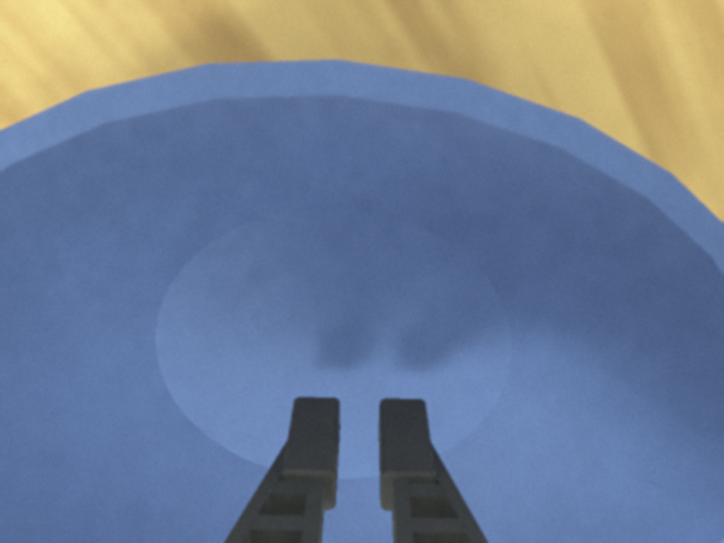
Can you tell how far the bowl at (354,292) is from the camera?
3.9 inches
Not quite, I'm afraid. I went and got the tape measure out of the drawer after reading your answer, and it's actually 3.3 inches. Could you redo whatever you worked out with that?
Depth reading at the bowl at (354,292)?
3.3 inches
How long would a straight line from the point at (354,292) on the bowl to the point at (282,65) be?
1.9 inches
